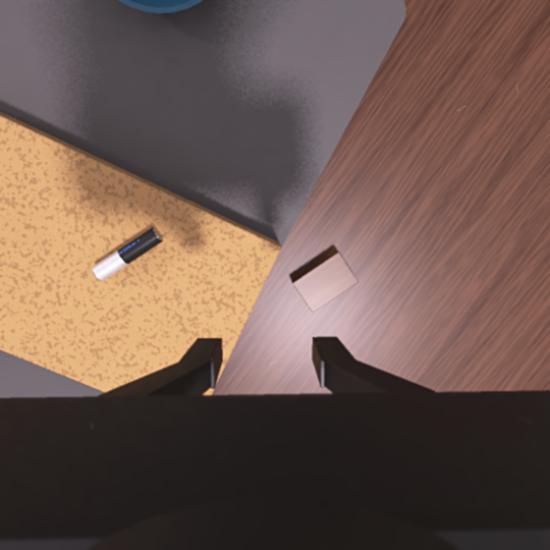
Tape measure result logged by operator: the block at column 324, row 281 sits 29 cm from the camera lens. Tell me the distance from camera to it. 29 cm
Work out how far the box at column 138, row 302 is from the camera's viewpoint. roughly 27 cm
